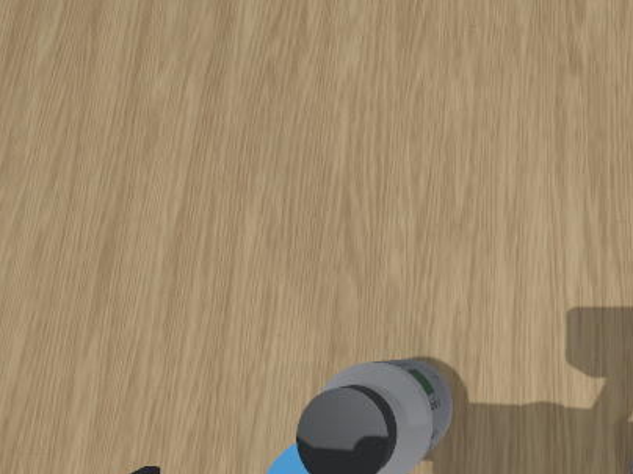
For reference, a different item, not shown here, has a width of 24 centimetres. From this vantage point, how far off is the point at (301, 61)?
Depth: 33.2 centimetres.
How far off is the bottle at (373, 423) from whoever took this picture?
The depth is 17.2 centimetres.
